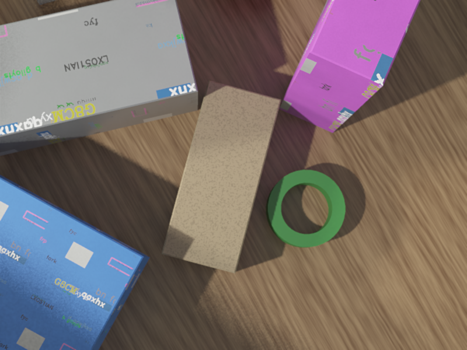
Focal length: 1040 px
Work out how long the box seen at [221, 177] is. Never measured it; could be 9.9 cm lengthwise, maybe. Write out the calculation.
Distance from the camera ≈ 61.7 cm
Opposite edges: (198, 263), (244, 90)
Apparent span = √((244 - 198)² + (263 - 90)²) = 179 px
Actual span = distance from the camera · apparent span / focal length = 61.7 · 179 / 1040 = 10.6 cm
